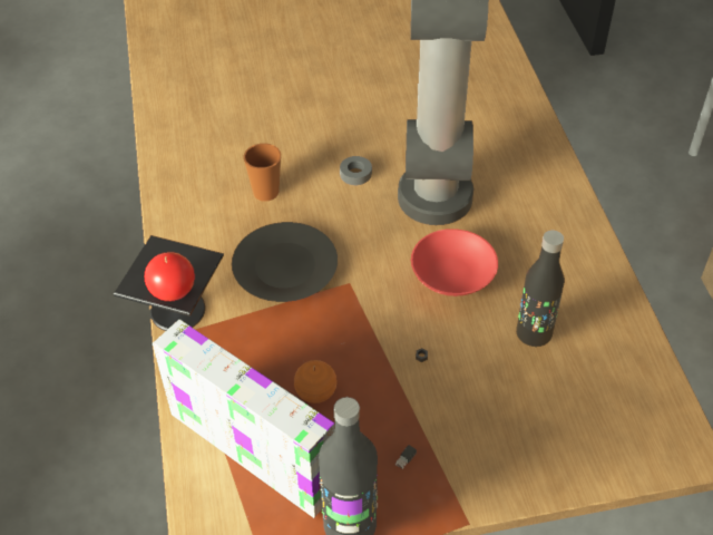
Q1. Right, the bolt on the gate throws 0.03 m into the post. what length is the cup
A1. Maybe 0.1 m.

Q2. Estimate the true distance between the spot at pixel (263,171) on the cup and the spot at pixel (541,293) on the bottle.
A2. roughly 0.56 m

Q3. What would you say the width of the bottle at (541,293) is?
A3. I'd estimate 0.06 m.

